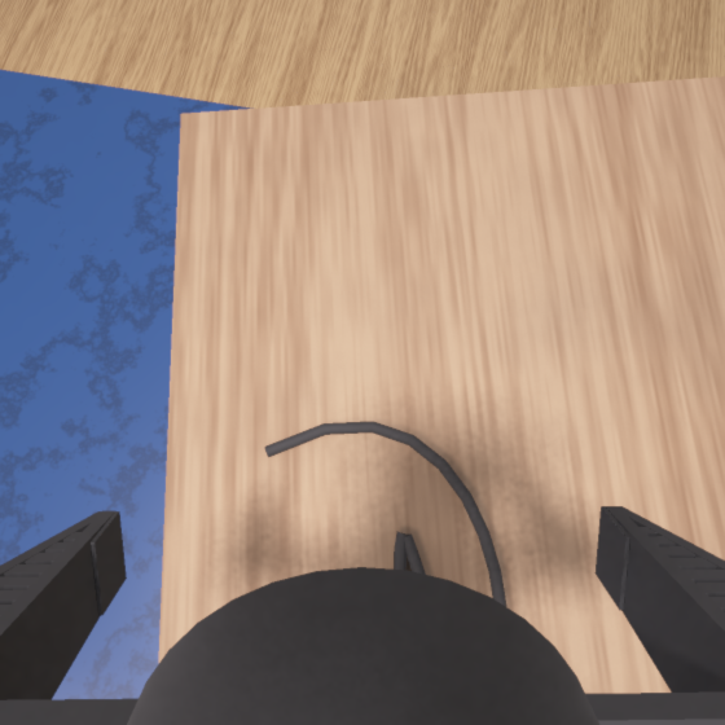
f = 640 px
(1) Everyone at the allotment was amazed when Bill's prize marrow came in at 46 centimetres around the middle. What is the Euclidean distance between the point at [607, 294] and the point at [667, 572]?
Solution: 26.2 centimetres
